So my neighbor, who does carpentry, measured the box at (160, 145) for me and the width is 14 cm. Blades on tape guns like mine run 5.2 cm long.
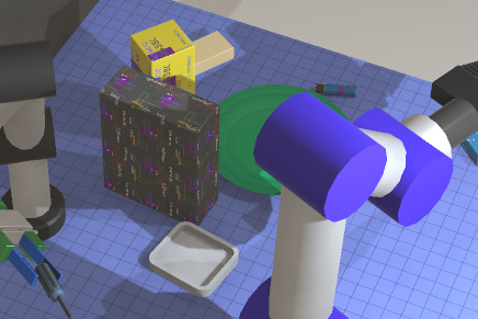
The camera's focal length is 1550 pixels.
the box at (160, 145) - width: 14 cm
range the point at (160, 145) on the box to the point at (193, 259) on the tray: 14 cm
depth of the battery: 191 cm
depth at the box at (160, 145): 169 cm
